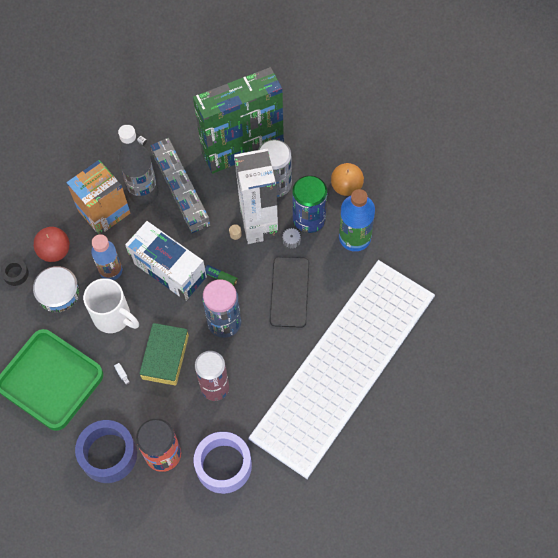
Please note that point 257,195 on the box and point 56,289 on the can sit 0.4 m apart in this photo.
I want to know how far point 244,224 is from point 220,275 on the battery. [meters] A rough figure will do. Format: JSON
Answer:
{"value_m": 0.1}
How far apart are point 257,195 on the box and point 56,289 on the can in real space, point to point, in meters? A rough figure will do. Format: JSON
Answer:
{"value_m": 0.4}
